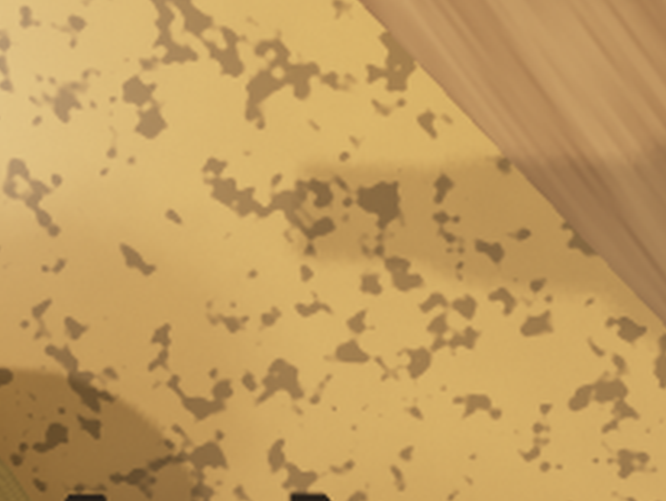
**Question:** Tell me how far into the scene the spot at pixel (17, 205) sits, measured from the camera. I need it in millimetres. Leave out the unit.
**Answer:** 239

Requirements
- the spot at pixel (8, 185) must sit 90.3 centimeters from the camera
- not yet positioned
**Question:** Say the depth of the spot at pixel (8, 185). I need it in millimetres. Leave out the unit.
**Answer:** 237

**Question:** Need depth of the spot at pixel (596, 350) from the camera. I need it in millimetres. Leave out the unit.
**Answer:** 251

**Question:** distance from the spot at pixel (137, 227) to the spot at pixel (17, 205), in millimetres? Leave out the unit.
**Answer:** 28

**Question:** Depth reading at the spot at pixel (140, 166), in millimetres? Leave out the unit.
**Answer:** 237

